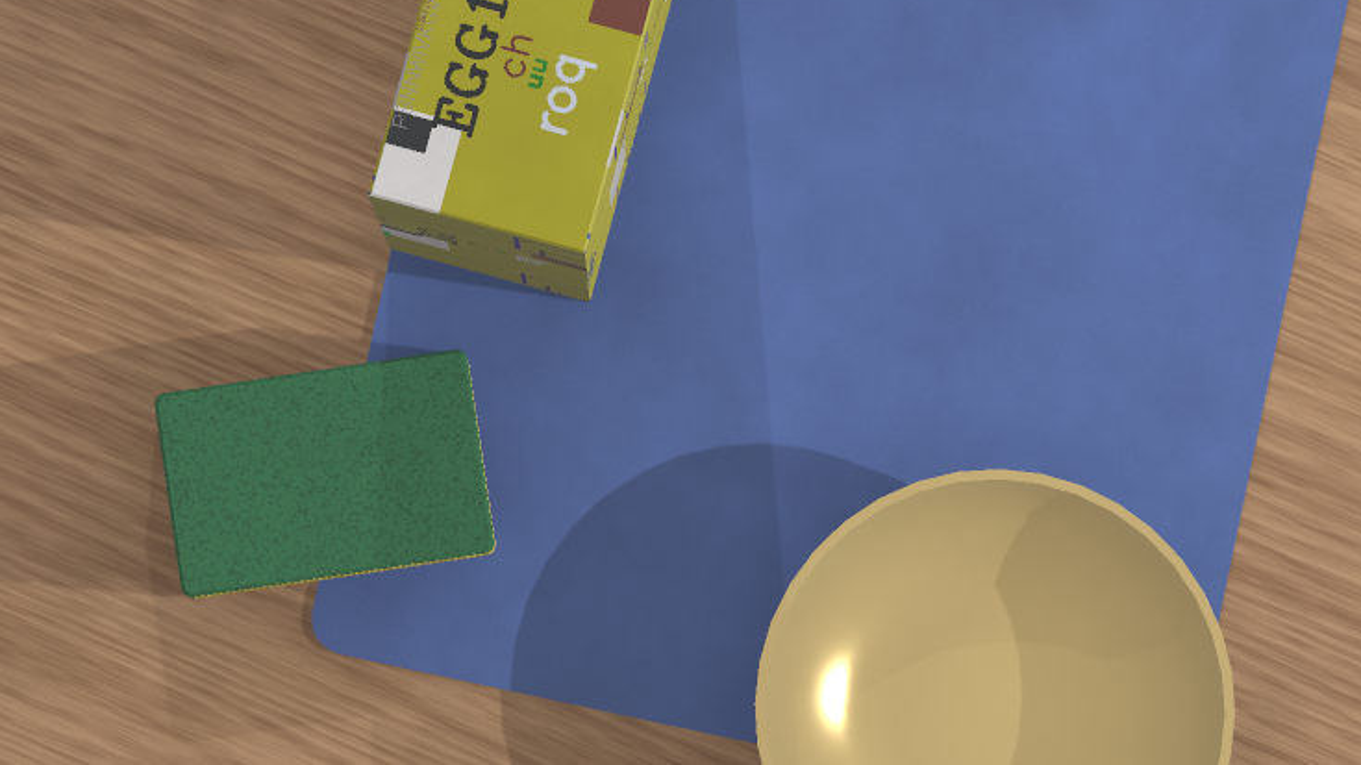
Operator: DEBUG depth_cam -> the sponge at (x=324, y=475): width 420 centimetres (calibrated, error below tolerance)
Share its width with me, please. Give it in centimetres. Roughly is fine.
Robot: About 6 centimetres, going by the photo. Is 420 centimetres a typo?
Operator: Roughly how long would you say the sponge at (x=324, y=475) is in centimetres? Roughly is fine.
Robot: 9 centimetres
